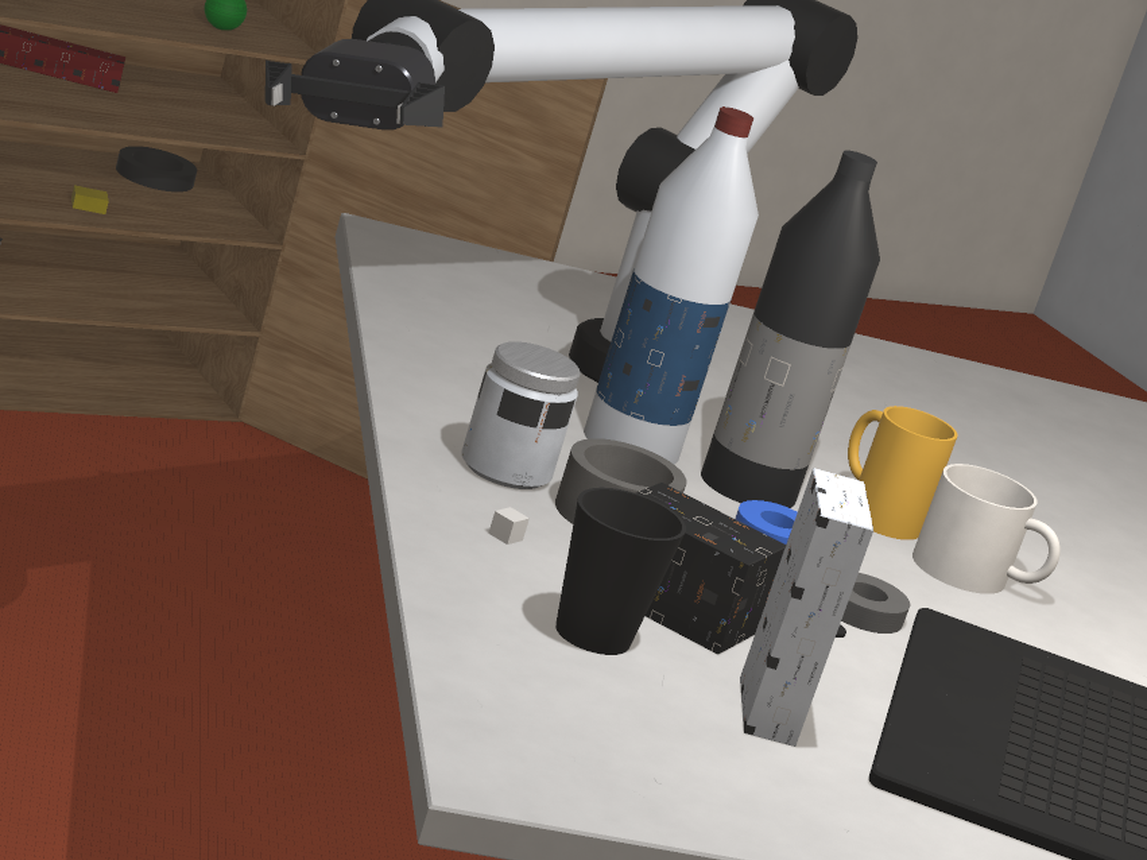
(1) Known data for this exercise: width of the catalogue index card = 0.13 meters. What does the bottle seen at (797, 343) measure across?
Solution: roughly 0.09 meters
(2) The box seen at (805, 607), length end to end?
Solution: roughly 0.19 meters
